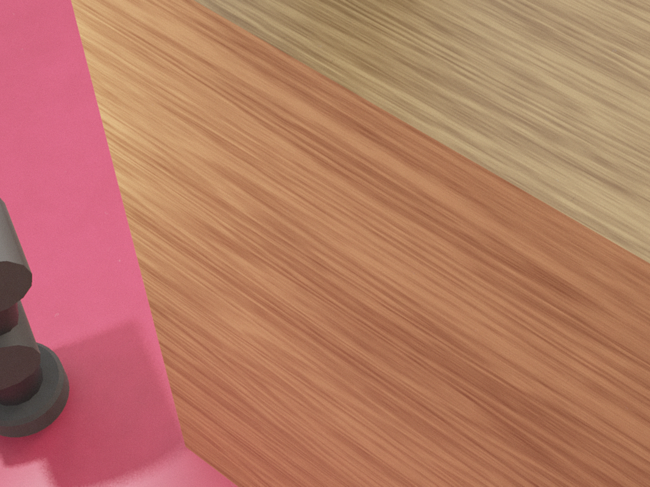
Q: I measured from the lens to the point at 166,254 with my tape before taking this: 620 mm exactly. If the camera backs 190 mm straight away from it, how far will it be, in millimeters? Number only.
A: 810
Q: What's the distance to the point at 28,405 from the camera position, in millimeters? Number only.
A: 926
